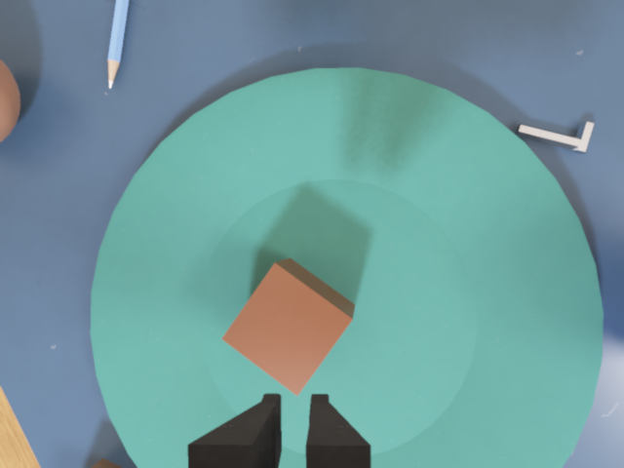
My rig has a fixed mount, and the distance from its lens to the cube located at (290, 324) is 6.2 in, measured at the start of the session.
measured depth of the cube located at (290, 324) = 6.2 in.
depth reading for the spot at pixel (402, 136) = 7 in.
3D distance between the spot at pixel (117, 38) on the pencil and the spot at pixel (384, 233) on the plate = 5.4 in.
